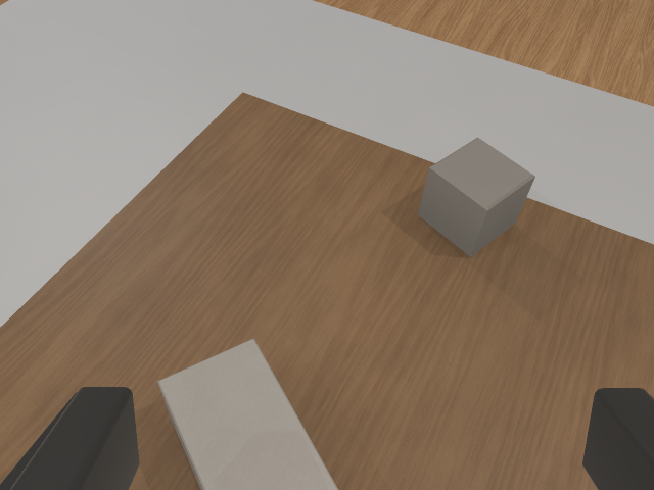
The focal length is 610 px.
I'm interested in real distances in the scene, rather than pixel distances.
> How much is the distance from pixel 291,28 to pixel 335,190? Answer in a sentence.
I get 13.3 centimeters.
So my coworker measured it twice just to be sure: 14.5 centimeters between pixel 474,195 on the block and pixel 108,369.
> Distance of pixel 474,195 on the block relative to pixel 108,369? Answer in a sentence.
It comes to 14.5 centimeters.
